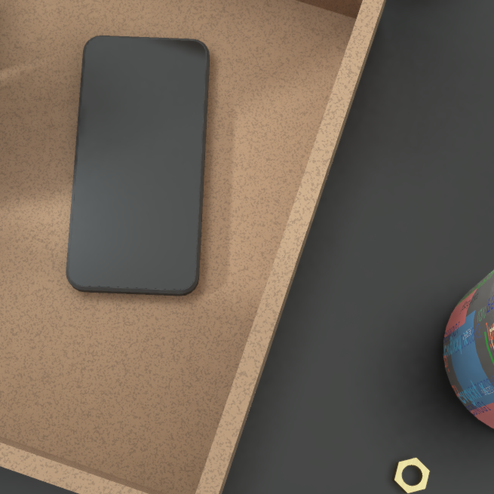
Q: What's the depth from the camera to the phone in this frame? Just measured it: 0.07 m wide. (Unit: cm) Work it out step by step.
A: Physical span = 7.0 cm (as stated)
Edges: (75, 162), (203, 168)
Span in the image = √((203 - 75)² + (168 - 162)²) = 128 px
Focal length ≈ 910 px
Depth = focal length · physical span / span in the image = 910 · 7.0 / 128 = 49.8 cm
